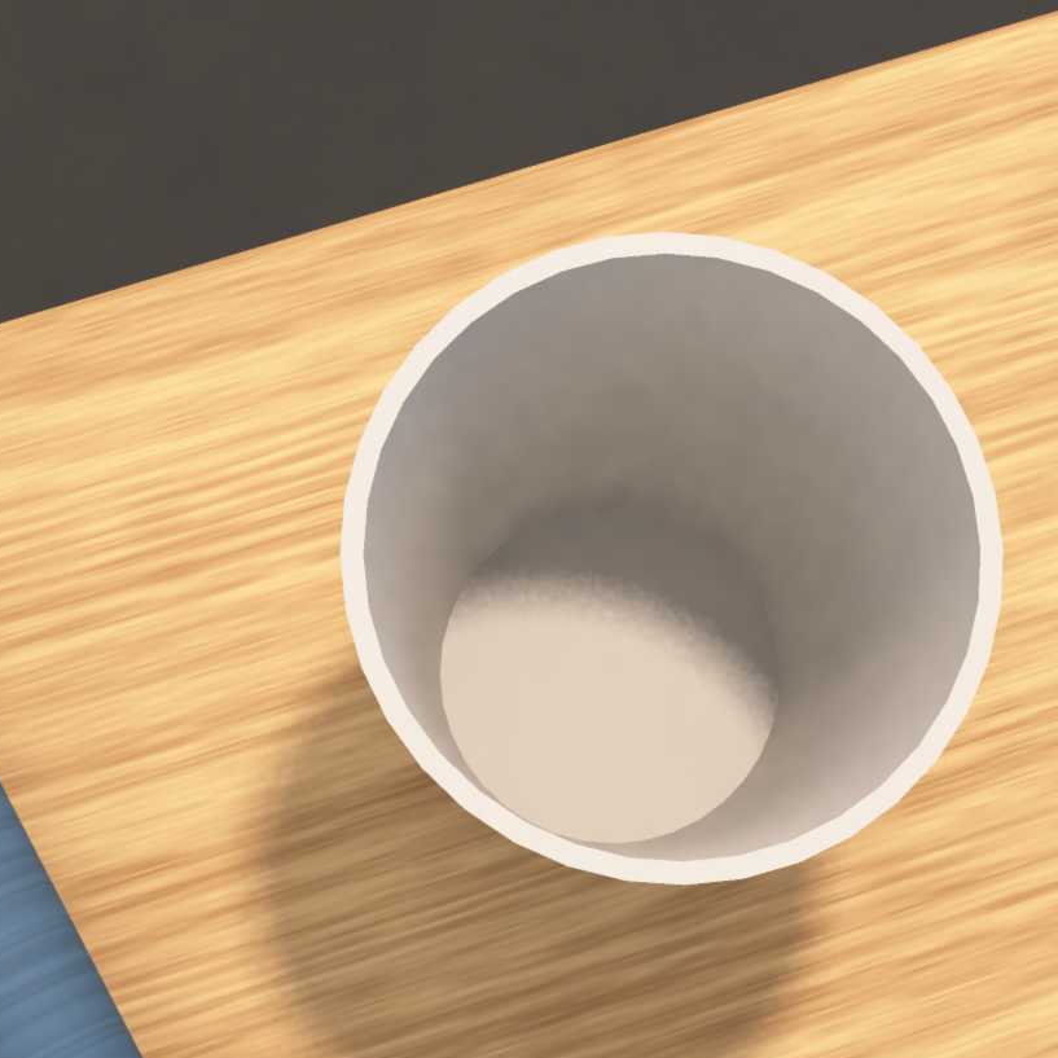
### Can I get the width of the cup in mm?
about 87 mm

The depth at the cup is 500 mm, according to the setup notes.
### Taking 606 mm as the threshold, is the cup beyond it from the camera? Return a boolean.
false

